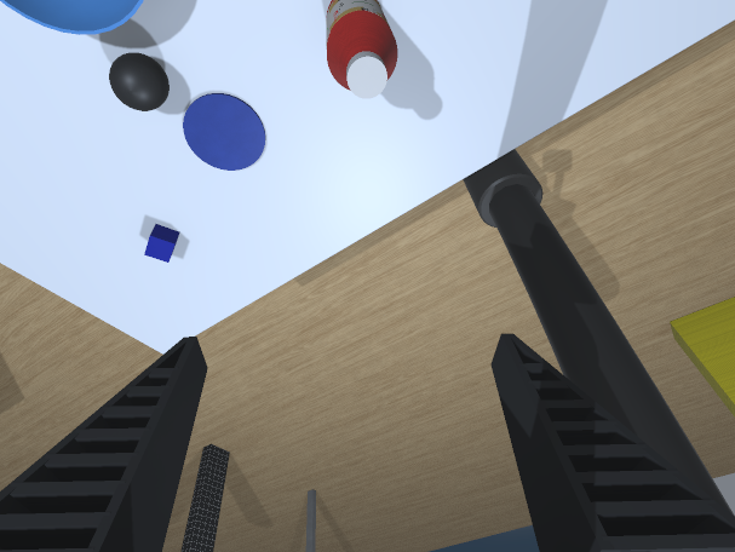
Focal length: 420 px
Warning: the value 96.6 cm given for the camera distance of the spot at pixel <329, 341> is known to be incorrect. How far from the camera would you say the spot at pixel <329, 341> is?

190.6 cm

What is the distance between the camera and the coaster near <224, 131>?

51.2 cm

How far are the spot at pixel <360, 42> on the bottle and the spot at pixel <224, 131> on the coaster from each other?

25.4 cm

